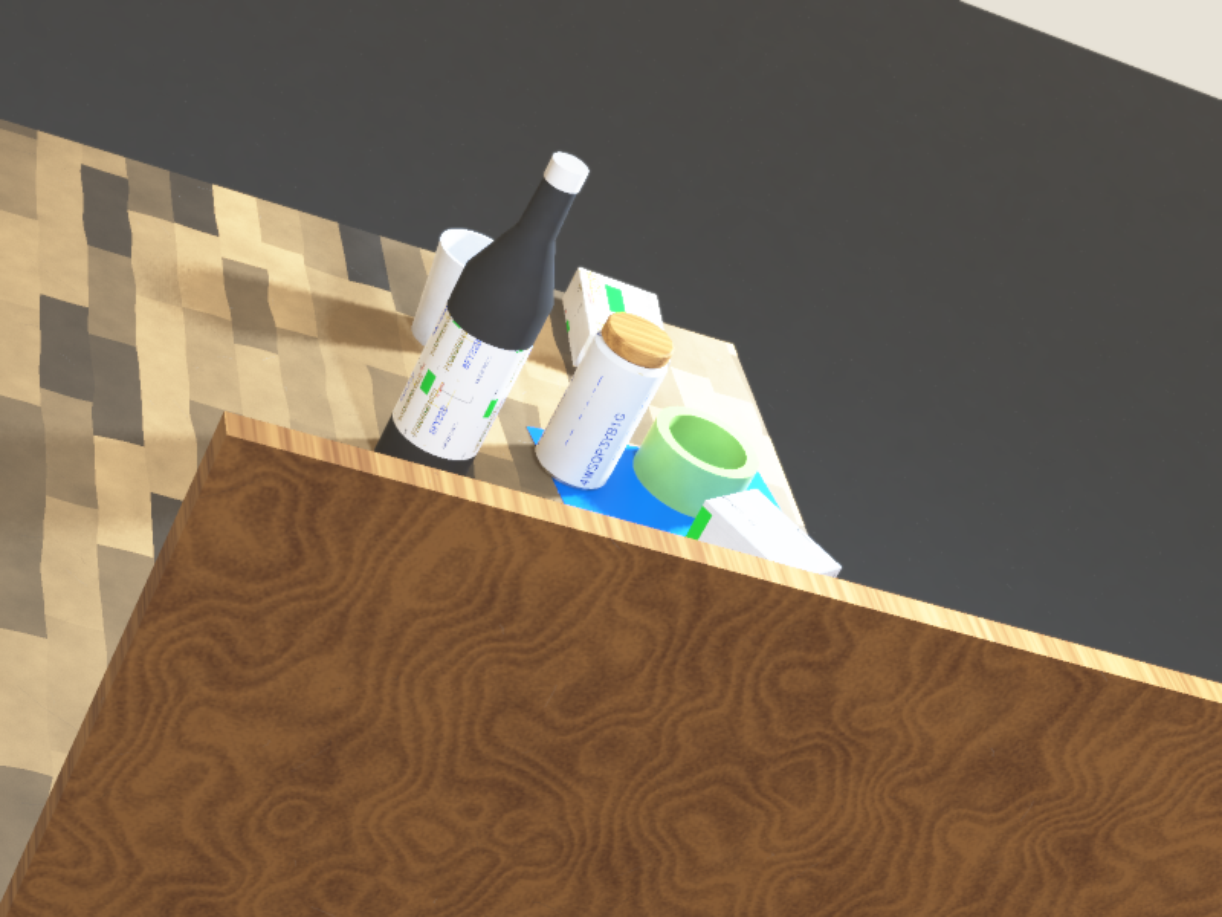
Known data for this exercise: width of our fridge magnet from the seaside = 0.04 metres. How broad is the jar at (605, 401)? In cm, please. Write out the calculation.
Depth ≈ 222.3 cm
Opposite edges: (570, 383), (639, 419)
Size in pixels = sqrt((639 - 570)^2 + (419 - 383)^2) = 78 px
Focal length ≈ 2670 px
True size = depth * size in pixels / focal length = 222.3 * 78 / 2670 = 6.5 cm
